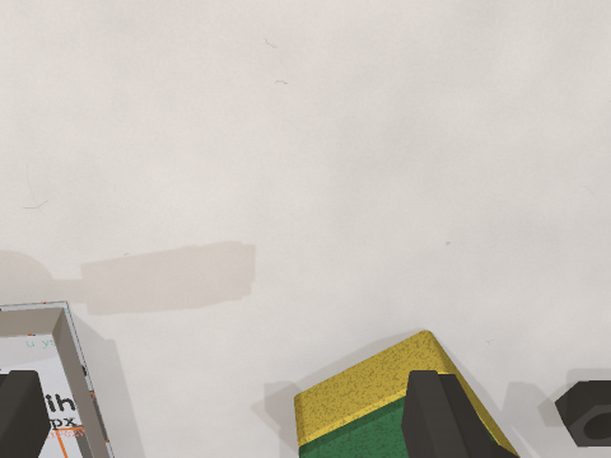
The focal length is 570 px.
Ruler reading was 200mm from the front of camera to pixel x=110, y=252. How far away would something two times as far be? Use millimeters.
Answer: That comes to 400mm.
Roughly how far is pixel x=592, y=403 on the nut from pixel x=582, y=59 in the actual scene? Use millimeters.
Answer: 144mm
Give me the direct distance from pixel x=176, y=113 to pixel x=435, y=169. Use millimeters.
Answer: It comes to 88mm.
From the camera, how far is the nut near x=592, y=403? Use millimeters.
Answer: 243mm from the camera.
